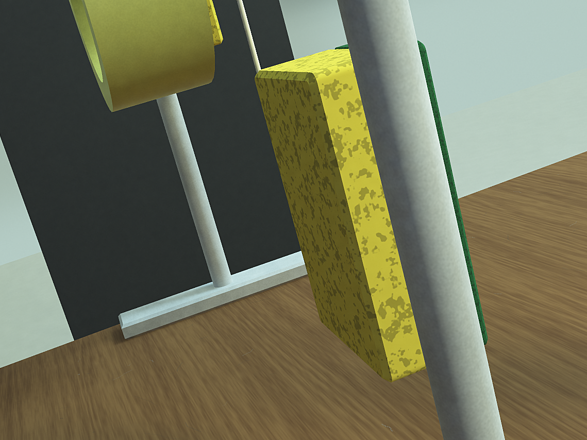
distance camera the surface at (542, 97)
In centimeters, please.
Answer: 466.3 centimeters
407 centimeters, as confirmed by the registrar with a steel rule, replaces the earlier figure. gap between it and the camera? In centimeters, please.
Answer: 407 centimeters
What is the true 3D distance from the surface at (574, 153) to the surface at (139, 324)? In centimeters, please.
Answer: 270.3 centimeters
